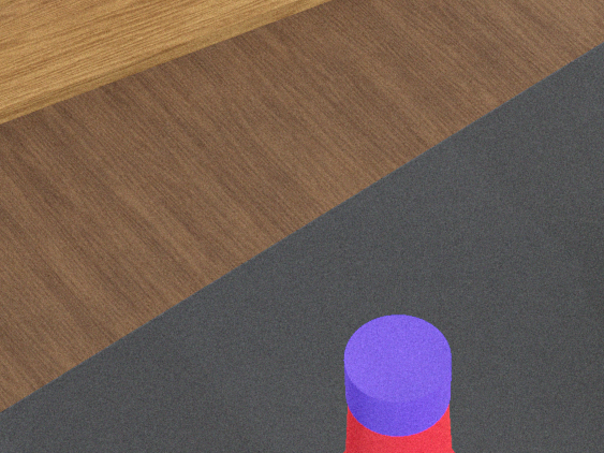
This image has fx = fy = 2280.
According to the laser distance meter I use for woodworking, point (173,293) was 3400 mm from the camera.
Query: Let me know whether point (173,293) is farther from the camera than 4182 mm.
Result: Nope.
